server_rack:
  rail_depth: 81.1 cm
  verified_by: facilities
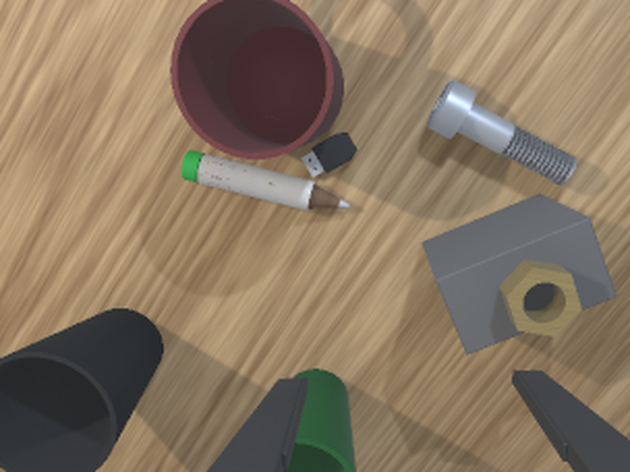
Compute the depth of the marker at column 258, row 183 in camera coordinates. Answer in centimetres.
35.2 cm
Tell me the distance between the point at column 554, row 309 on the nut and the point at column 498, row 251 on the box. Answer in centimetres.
4 cm
